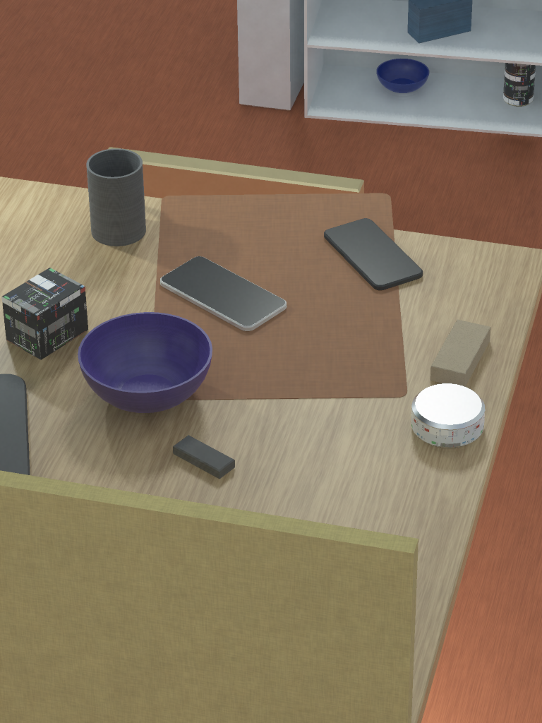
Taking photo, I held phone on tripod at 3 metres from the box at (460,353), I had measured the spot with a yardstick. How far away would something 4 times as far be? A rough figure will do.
12 metres
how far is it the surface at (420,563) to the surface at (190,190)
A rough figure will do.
roughly 2.2 metres
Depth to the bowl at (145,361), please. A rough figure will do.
roughly 3 metres
